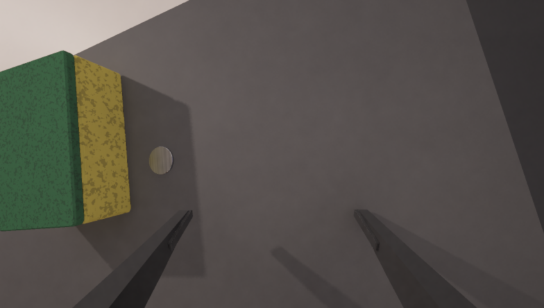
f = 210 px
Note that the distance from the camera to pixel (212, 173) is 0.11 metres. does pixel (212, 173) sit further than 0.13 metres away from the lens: No
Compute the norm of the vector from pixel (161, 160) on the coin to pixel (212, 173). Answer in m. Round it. 0.03 metres
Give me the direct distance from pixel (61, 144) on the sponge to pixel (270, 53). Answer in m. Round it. 0.11 metres
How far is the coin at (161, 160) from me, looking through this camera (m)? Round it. 0.12 metres
